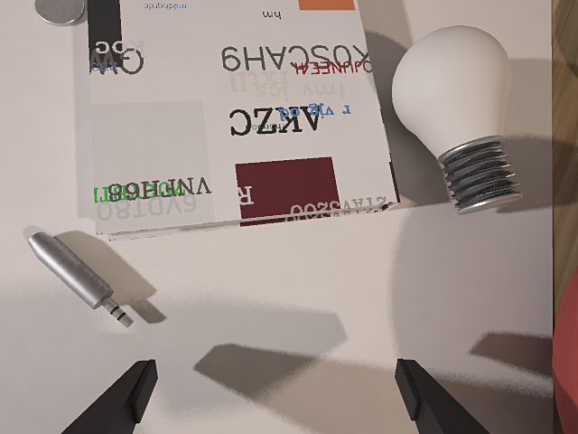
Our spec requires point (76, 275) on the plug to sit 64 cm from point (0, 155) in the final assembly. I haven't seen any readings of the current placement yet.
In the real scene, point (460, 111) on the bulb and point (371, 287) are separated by 8 cm, point to point.
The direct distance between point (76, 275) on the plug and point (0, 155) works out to 6.2 cm.
